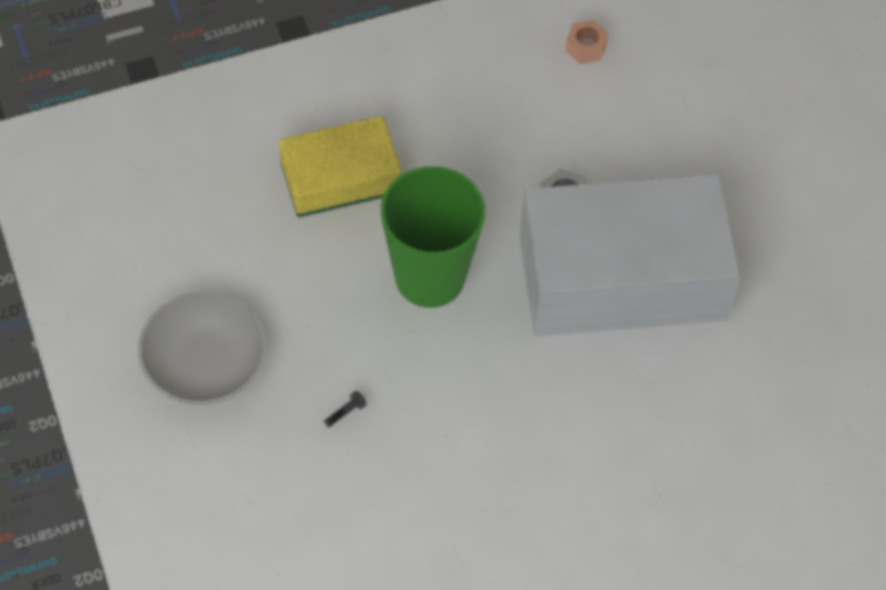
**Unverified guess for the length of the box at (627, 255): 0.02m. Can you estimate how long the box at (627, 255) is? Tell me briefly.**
It's 0.16m long.

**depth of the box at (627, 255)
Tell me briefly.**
Roughly 1.73m from the viewpoint.

